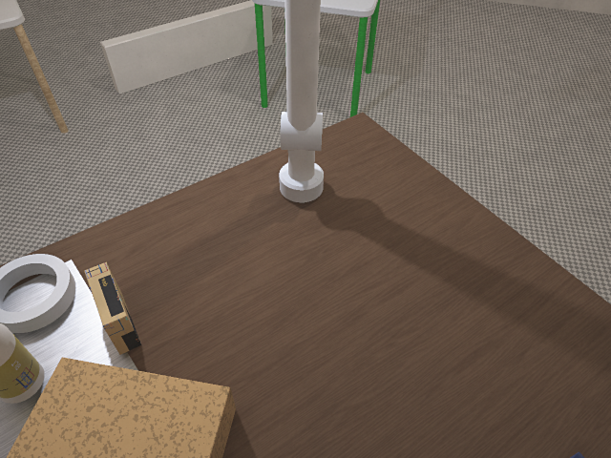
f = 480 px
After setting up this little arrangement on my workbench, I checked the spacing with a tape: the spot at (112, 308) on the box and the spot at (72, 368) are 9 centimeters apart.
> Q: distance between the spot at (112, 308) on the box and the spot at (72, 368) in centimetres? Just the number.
9
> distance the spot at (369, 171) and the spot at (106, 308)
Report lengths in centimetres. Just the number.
56.6
